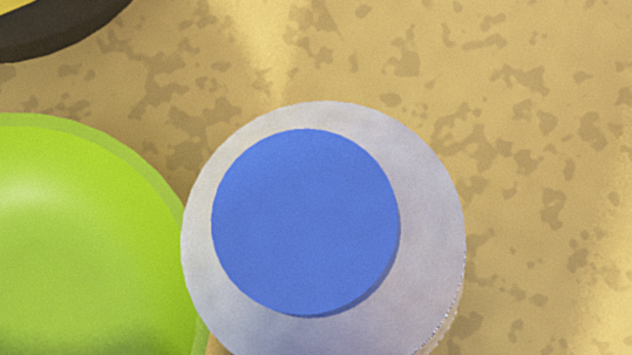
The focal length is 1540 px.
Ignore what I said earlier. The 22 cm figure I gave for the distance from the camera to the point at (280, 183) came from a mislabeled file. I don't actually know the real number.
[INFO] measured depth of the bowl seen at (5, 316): 36 cm
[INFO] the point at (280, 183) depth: 25 cm
